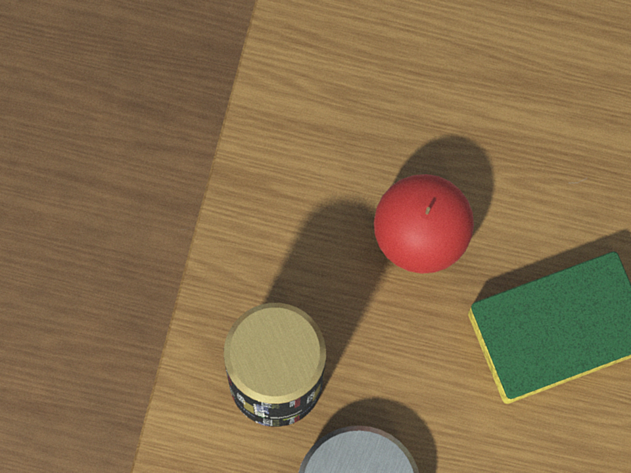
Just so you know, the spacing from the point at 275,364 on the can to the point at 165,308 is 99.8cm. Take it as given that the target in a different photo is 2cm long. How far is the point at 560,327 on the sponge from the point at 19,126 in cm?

Straight line: 108.9cm.

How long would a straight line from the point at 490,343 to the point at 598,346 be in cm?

Straight line: 7.5cm.

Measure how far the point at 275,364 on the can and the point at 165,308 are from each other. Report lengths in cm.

You said it's 99.8cm.

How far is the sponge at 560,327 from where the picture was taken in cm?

127.8cm.

